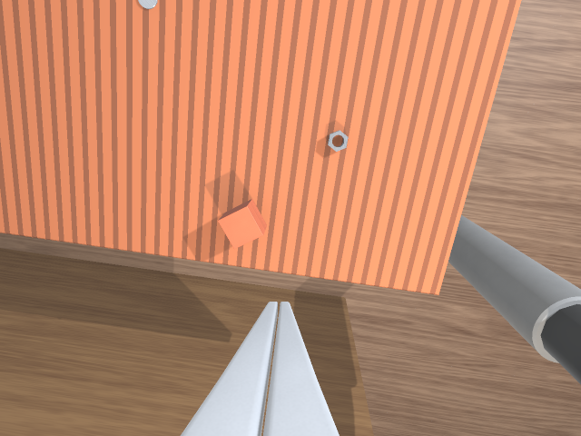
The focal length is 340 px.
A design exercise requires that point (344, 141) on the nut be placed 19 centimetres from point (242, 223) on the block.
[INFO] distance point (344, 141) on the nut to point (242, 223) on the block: 13.8 centimetres
